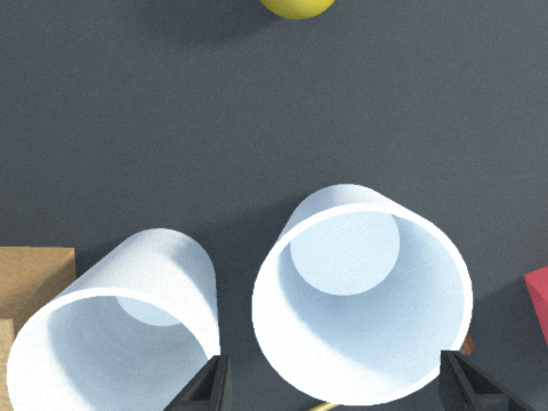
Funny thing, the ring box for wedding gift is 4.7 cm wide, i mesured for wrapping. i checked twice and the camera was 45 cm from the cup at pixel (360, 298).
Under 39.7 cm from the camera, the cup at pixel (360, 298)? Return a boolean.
False
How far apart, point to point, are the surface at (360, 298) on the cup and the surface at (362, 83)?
Straight line: 14.3 cm.
